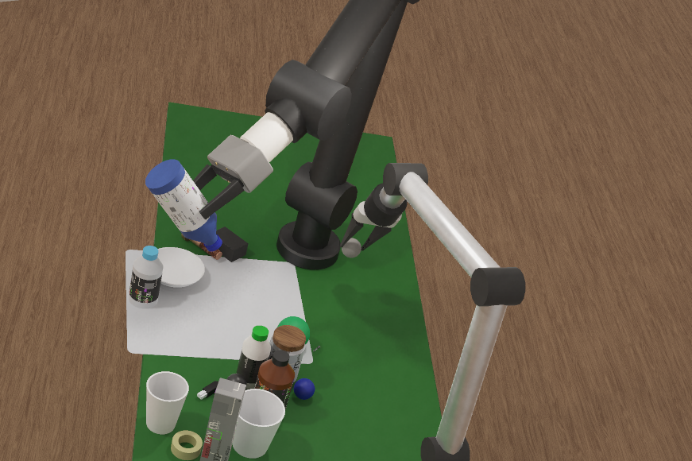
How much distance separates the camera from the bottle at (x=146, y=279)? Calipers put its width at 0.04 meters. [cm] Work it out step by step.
True size = 4.0 cm (given)
Endpoints: (132, 274), (160, 279)
Size in pixels = √((160 - 132)² + (279 - 274)²) = 28 px
Focal length ≈ 1200 px
Distance = focal length × true size / size in pixels = 1200 × 4.0 / 28 = 171.4 cm
